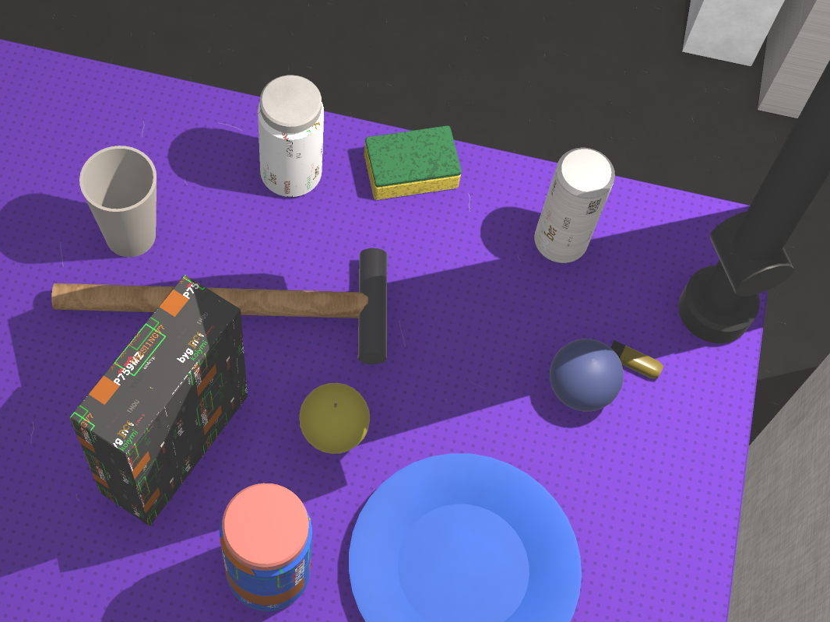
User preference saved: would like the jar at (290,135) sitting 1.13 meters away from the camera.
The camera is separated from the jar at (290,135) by 1.27 meters.
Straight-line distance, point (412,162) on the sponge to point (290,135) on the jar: 0.15 meters.
